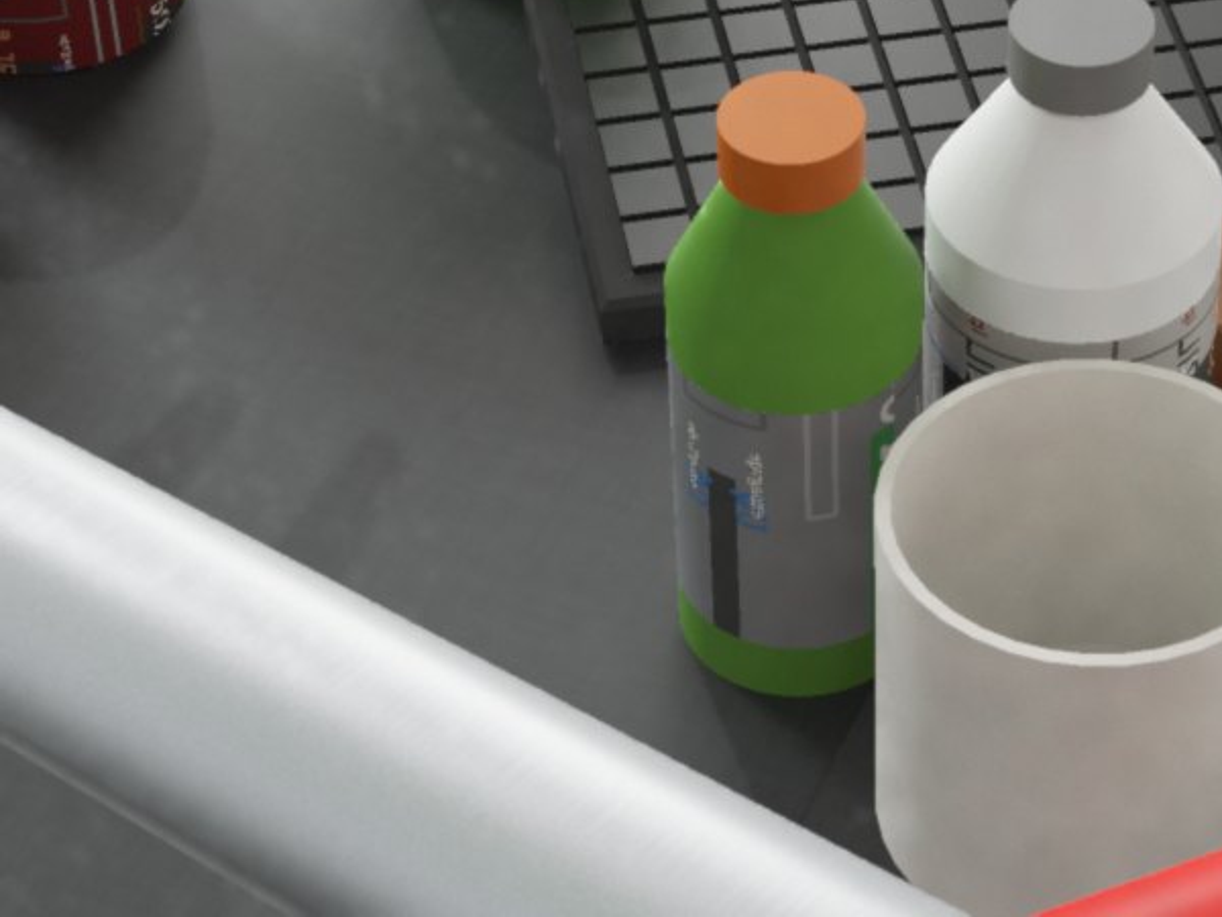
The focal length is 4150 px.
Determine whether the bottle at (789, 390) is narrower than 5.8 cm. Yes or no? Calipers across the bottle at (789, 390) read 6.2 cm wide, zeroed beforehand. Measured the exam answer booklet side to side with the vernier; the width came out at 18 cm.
No
